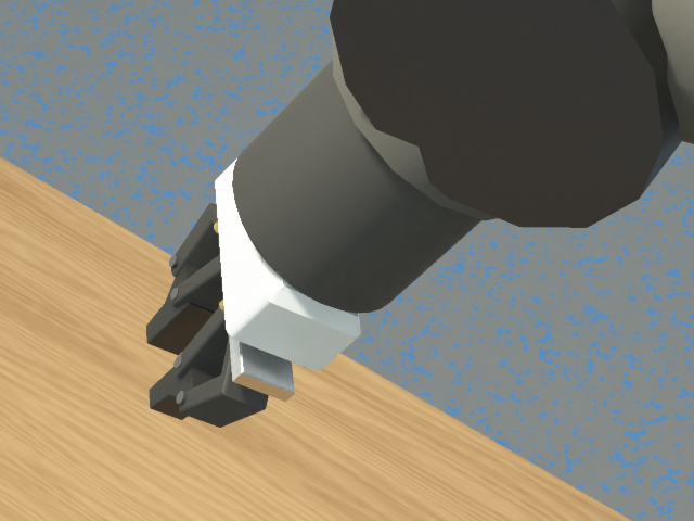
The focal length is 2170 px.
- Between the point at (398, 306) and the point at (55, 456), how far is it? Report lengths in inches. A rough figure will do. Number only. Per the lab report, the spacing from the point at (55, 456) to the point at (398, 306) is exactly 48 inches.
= 48
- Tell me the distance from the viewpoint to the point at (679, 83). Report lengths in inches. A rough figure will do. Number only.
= 23
